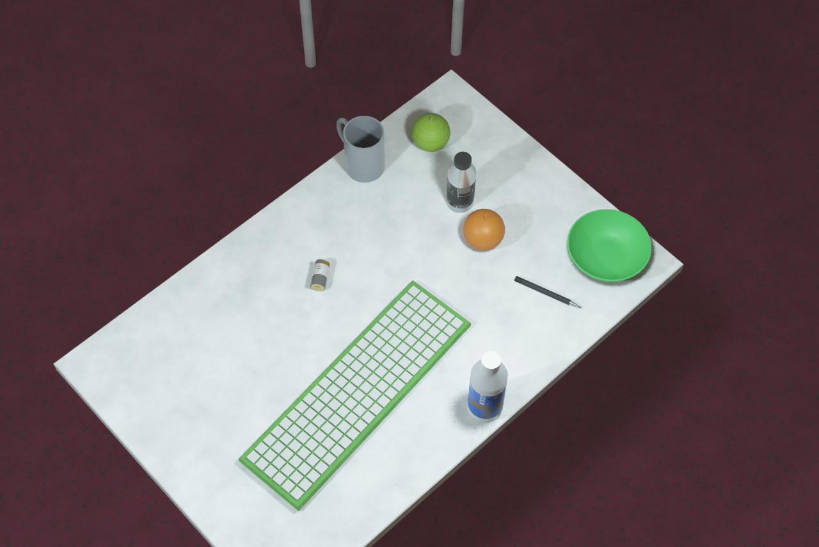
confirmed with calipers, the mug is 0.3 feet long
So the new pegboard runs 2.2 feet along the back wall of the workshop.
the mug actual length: 0.3 feet
